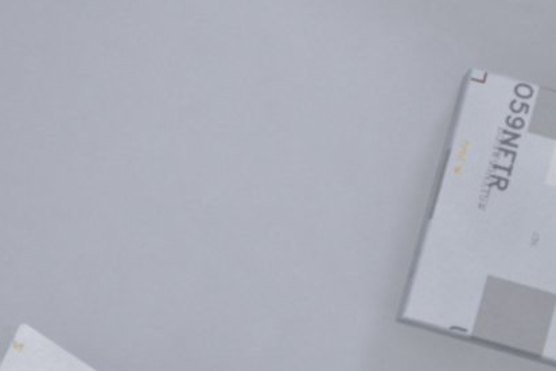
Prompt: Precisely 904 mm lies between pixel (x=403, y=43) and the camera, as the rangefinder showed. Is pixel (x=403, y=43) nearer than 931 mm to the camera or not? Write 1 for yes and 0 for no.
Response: 1

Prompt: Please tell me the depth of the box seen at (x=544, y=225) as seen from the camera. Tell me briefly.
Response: 874 mm.

